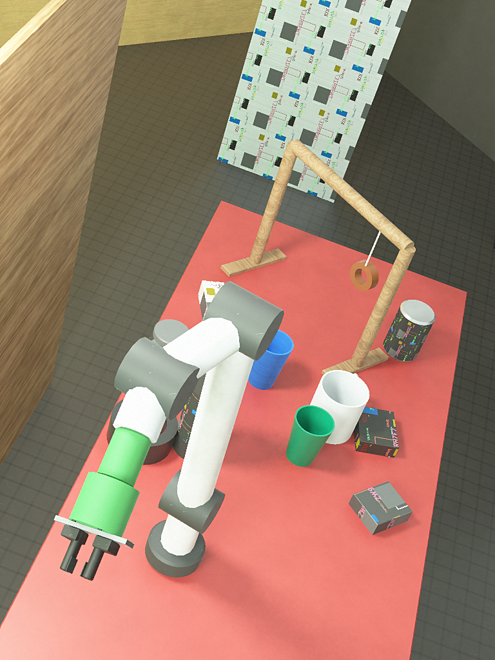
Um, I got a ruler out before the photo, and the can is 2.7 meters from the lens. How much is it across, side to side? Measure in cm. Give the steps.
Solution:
Depth ≈ 270.0 cm (from the question)
Edge pixels: (392, 322), (425, 338)
Size in the image = √((425 − 392)² + (338 − 322)²) = 37 px
Focal length ≈ 1080 px
Physical size = depth × size in the image ÷ focal length = 270.0 × 37 ÷ 1080 = 9.2 cm
